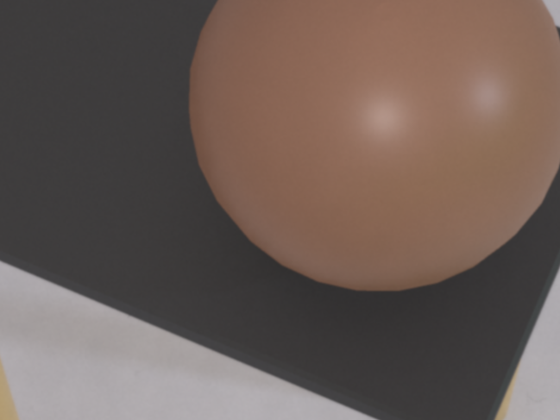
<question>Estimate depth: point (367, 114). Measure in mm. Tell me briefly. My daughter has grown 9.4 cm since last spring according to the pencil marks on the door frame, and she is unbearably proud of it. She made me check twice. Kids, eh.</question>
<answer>The camera is separated from point (367, 114) by 400 mm.</answer>
